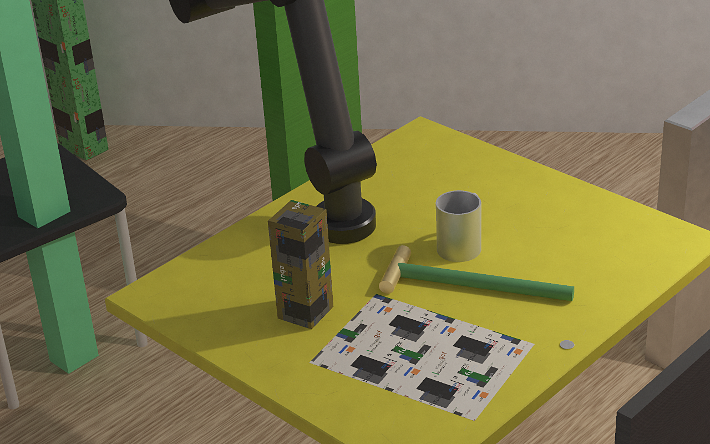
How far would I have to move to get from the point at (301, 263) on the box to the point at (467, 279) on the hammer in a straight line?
Around 1 foot

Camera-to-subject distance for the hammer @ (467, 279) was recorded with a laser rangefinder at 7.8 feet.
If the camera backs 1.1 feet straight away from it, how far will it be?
8.9 feet

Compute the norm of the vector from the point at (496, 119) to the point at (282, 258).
Around 8.1 feet

